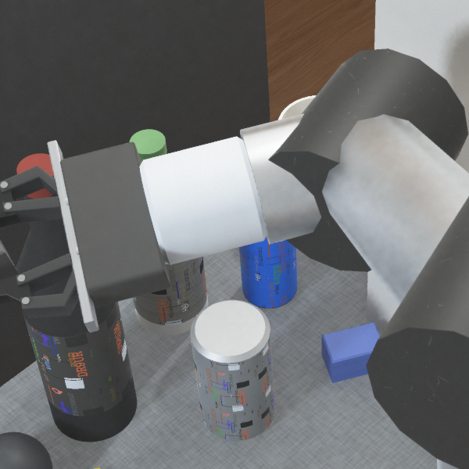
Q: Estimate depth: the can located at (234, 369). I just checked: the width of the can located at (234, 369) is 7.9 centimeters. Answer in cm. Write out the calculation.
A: True size = 7.9 cm (from the question)
Opposite edges: (196, 372), (272, 368)
Size in pixels = √((272 − 196)² + (372 − 368)²) = 76 px
Focal length ≈ 1290 px
Depth = focal length × true size / size in pixels = 1290 × 7.9 / 76 = 134.1 cm
